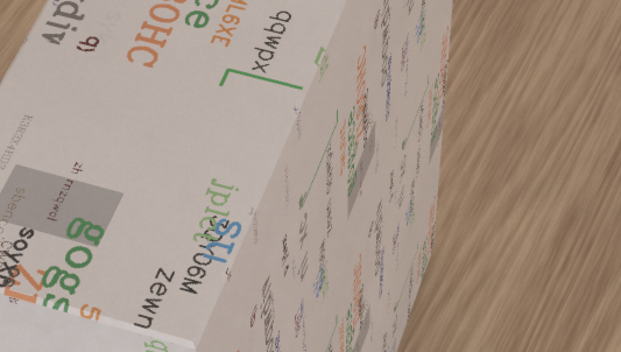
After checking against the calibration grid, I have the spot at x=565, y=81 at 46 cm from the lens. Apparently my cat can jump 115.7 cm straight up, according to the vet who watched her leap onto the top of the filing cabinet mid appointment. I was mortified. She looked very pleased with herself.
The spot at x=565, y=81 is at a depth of 46 cm.
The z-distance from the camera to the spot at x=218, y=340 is 23.5 cm.
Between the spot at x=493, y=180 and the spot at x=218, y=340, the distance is 21.5 cm.
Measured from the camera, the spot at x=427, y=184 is 39 cm away.
